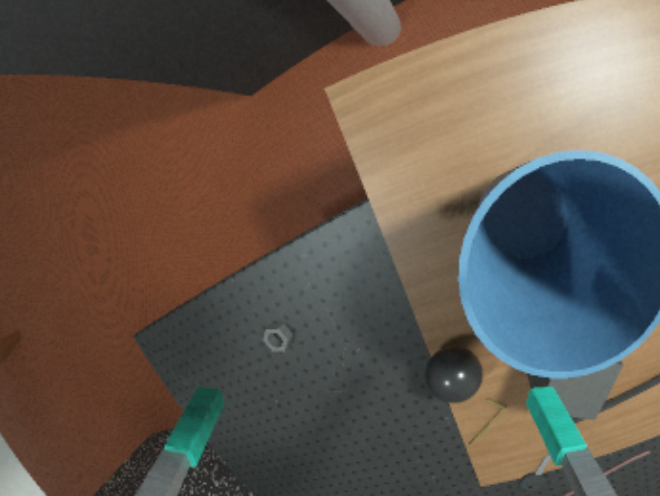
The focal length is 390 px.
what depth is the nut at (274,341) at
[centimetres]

around 29.8 cm

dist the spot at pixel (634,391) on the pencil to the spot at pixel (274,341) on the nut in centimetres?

around 28.8 cm

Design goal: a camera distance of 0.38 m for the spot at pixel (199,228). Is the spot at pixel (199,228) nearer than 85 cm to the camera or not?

no

